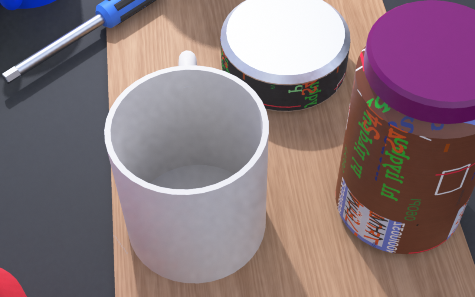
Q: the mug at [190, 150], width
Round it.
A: Approximately 0.08 meters.
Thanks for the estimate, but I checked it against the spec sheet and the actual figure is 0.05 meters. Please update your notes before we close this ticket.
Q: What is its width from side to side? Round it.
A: 0.05 meters
